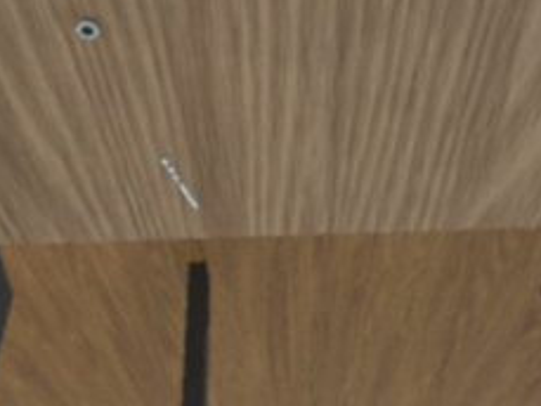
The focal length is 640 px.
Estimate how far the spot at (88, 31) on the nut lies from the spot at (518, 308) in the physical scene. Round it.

about 2.51 m

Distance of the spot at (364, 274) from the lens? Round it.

about 2.33 m

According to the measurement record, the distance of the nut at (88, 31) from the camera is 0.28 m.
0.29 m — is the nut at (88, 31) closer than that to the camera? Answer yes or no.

yes

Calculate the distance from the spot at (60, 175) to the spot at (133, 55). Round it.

about 0.11 m

